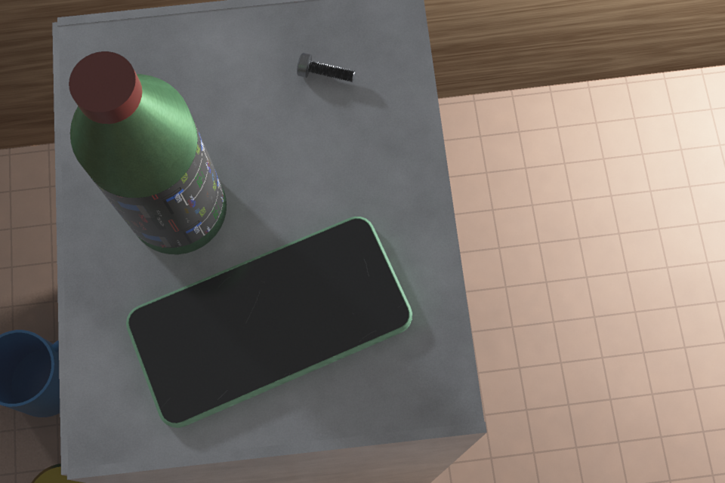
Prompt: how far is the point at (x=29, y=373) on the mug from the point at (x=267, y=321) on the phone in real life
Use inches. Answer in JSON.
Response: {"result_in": 27.3}

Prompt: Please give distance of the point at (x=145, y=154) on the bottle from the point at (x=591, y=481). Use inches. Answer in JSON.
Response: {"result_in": 32.4}

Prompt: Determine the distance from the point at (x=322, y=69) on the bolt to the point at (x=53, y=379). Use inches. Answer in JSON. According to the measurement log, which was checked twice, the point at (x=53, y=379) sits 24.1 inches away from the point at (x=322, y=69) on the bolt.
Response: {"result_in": 24.1}

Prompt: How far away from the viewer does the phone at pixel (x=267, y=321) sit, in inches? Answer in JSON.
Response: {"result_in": 22.7}

